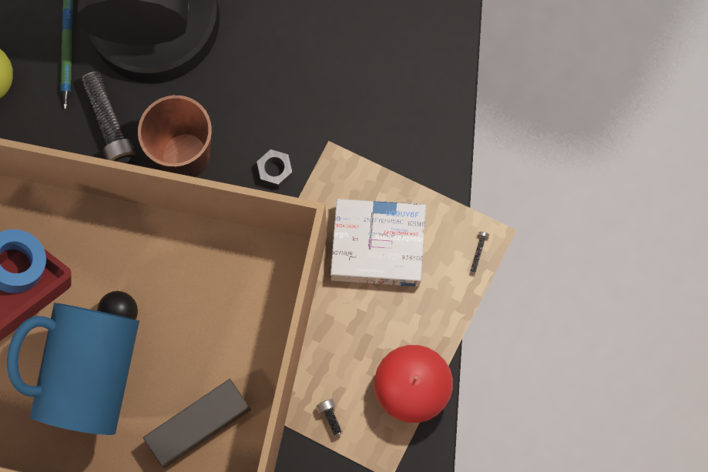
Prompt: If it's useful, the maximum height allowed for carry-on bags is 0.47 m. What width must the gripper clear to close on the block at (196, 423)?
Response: about 0.035 m

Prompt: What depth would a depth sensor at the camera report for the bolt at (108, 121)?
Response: about 1.21 m

